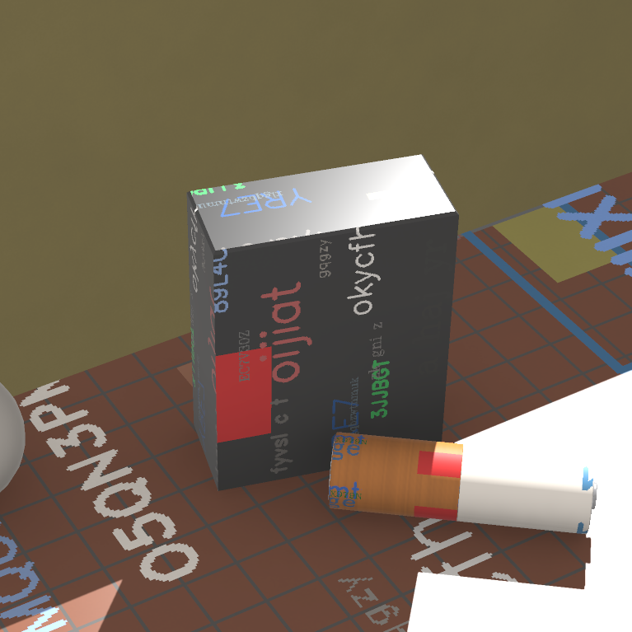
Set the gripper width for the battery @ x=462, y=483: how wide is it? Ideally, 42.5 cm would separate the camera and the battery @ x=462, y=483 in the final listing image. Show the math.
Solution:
Depth ~ 52.4 cm
Edge pixels: (459, 521), (467, 444)
Size in pixels = sqrt((467 - 459)**2 + (521 - 444)**2) = 77 px
Focal length ~ 1950 px
True size = depth * size in pixels / focal length = 52.4 * 77 / 1950 = 2.1 cm
